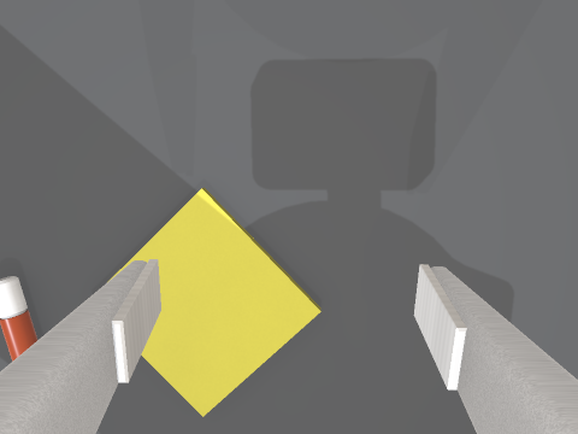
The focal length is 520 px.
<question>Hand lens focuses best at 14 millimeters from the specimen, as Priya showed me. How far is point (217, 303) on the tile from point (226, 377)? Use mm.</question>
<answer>Approximately 26 millimeters.</answer>
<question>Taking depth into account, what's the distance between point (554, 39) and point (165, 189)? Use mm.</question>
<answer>approx 127 millimeters</answer>
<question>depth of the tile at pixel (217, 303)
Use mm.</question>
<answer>I'd estimate 170 millimeters.</answer>
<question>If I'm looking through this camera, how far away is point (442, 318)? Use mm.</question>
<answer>Approximately 111 millimeters.</answer>
